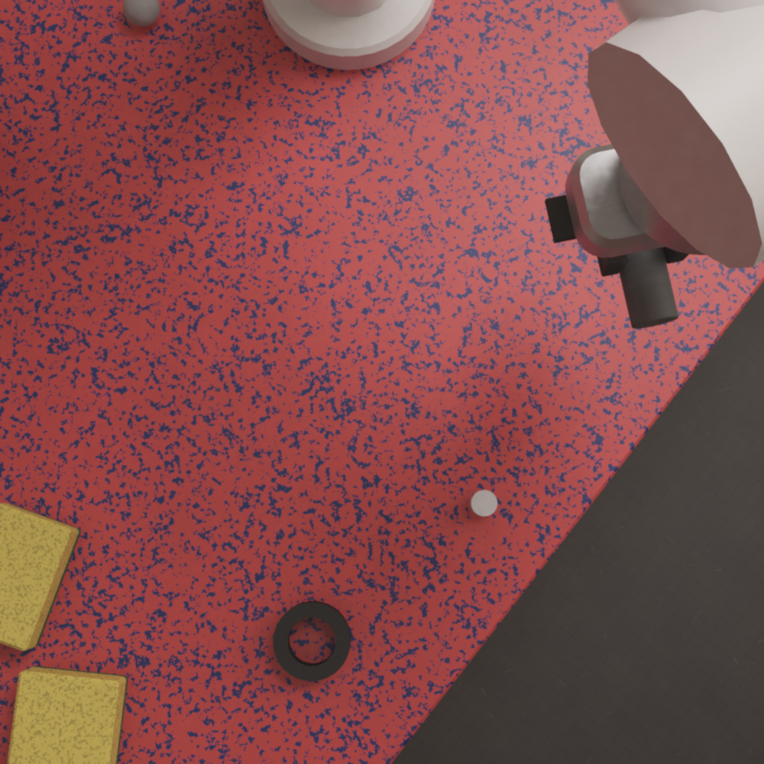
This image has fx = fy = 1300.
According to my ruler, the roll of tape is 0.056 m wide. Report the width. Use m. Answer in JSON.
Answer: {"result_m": 0.056}
